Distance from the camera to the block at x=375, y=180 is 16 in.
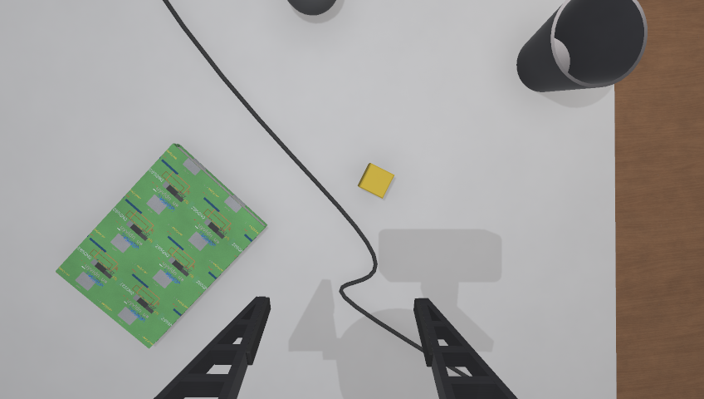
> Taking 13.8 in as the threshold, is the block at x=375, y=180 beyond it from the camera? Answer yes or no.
Yes
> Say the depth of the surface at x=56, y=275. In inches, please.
About 17.2 in
